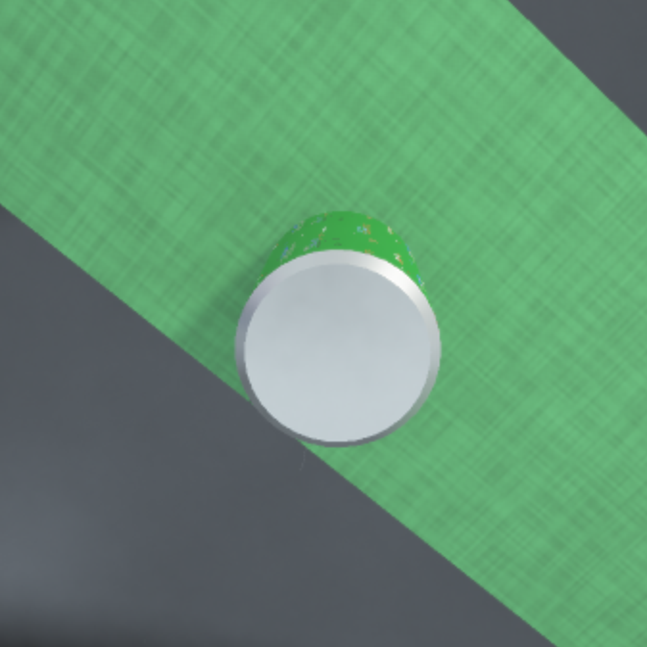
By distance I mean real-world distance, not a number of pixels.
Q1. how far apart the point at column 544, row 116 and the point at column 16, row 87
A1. 23.6 cm

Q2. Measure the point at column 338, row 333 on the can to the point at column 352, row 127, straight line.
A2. 12.8 cm

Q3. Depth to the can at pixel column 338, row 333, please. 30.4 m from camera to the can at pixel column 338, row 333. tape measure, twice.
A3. 30.4 m can't be right. It looks like about 30.4 cm.

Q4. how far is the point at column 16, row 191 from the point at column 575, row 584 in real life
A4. 34.2 cm

